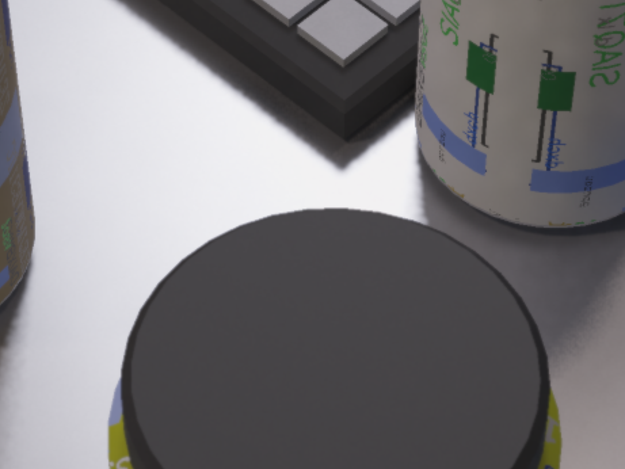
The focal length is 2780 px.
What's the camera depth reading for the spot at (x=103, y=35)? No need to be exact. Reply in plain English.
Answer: In camera coordinates, the spot at (x=103, y=35) has a depth of 71 centimeters.
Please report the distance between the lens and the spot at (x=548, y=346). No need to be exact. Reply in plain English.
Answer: Seen from the camera, the spot at (x=548, y=346) lies at a depth of 66 centimeters.
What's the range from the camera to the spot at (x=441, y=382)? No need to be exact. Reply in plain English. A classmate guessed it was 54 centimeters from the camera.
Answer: The distance from the camera to the spot at (x=441, y=382) is 50 centimeters.
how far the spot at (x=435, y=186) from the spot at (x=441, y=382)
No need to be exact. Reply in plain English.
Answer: The distance from the spot at (x=435, y=186) to the spot at (x=441, y=382) is 19 centimeters.
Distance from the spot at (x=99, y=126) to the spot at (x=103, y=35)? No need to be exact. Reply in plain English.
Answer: Between the spot at (x=103, y=35) and the spot at (x=99, y=126), the distance is 3 centimeters.
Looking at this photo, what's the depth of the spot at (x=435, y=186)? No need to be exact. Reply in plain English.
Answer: The z-distance from the camera to the spot at (x=435, y=186) is 69 centimeters.
